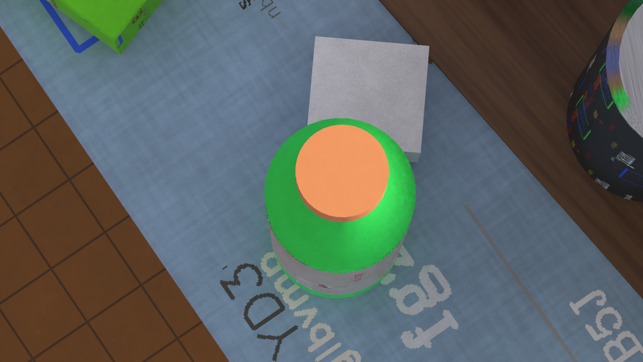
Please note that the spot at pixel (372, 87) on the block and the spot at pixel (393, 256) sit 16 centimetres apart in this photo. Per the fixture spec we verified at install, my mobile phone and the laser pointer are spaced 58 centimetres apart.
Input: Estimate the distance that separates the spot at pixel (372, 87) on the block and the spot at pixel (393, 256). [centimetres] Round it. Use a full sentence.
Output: The Euclidean distance from the spot at pixel (372, 87) on the block to the spot at pixel (393, 256) measures 16 centimetres.
